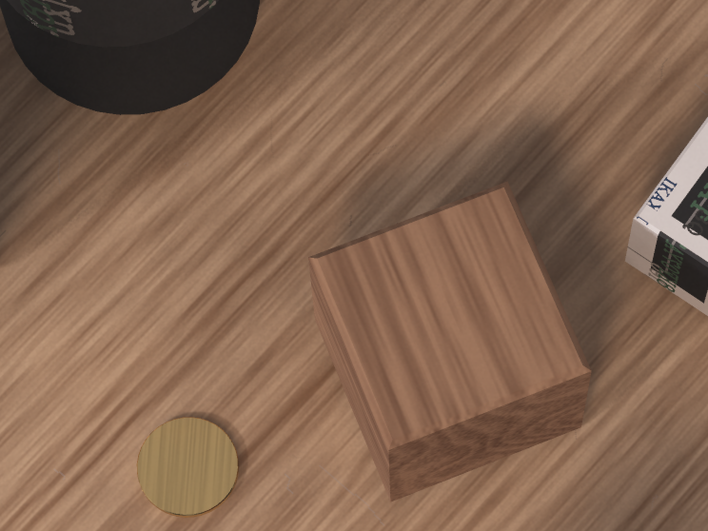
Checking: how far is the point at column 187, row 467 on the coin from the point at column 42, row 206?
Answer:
I get 3 inches.
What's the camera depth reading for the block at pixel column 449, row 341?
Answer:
It's about 25 inches away.
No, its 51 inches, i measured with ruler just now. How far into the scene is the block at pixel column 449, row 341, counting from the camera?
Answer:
No need to estimate: it's 51 inches.
